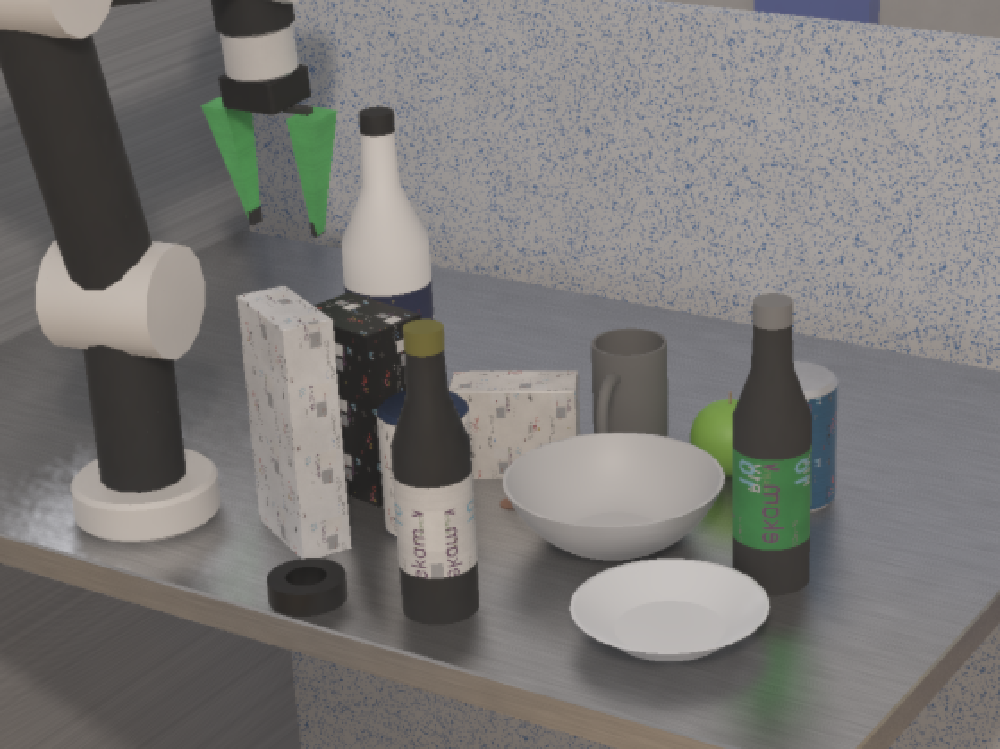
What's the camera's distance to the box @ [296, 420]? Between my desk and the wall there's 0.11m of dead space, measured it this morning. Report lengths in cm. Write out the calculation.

Actual span ≈ 21.7 cm
Edges: (282, 286), (309, 556)
Span in the image = sqrt((309 - 282)^2 + (556 - 286)^2) = 271 px
Focal length ≈ 2250 px
Depth = focal length * actual span / span in the image = 2250 * 21.7 / 271 = 180.2 cm
